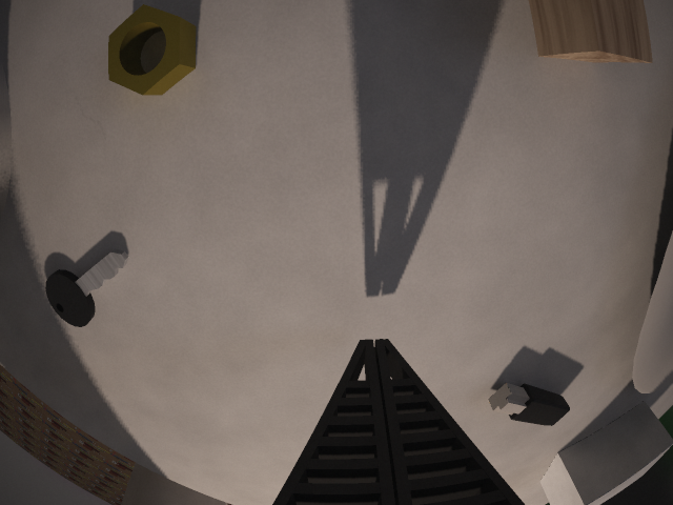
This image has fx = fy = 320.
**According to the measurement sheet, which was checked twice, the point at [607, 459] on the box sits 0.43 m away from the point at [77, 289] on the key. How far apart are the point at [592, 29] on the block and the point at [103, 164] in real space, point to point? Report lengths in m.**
0.166

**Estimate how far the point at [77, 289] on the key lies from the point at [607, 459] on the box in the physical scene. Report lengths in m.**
0.43

